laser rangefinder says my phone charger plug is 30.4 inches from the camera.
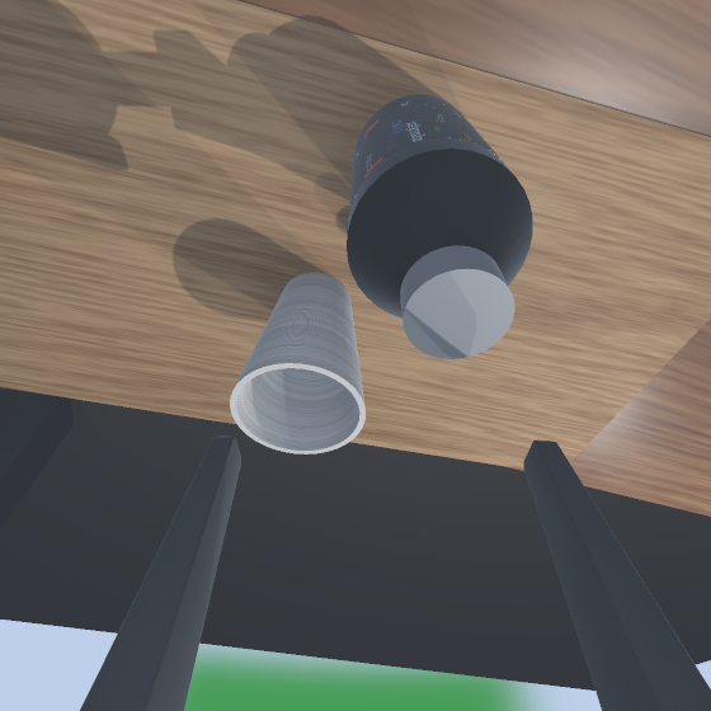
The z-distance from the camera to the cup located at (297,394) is 9.7 inches.
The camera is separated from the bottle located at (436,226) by 4.6 inches.
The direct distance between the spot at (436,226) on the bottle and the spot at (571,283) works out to 7.3 inches.
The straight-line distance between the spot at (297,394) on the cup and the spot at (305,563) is 104 inches.
